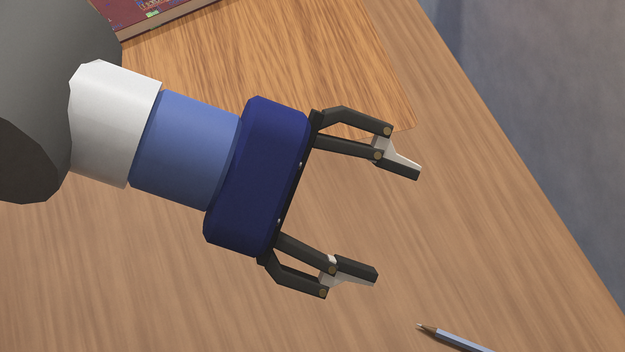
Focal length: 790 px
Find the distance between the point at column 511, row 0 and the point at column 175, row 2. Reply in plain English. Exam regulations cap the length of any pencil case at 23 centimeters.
58 centimeters
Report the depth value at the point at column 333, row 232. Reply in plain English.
65.7 centimeters.
